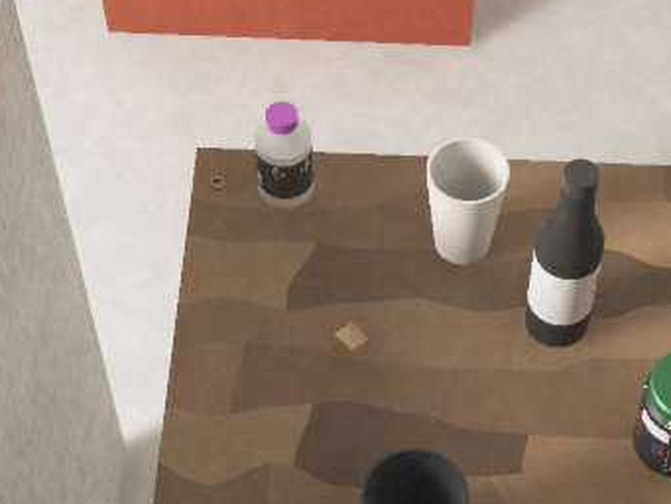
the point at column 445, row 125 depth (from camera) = 2.62 metres
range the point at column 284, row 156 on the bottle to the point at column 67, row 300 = 0.38 metres
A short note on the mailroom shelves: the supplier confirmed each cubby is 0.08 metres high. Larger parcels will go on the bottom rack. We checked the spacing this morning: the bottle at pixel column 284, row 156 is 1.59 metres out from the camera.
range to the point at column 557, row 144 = 2.51 metres
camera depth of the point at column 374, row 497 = 1.42 metres
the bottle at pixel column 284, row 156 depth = 1.59 metres
